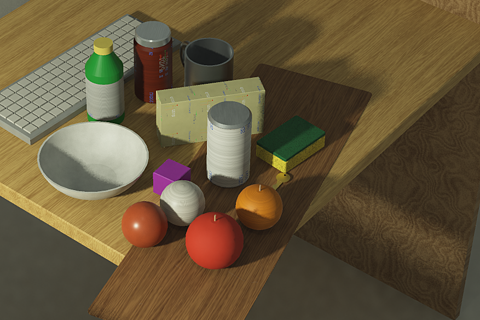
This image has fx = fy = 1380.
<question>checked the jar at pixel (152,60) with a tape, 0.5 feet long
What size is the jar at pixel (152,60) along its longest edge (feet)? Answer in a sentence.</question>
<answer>The answer is 0.5 feet.</answer>
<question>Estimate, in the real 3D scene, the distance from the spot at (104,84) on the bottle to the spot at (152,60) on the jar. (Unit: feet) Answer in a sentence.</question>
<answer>It comes to 0.3 feet.</answer>
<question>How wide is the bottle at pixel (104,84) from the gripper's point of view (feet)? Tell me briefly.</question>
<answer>0.2 feet</answer>
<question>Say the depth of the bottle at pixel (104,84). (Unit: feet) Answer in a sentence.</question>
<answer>That's 7.9 feet.</answer>
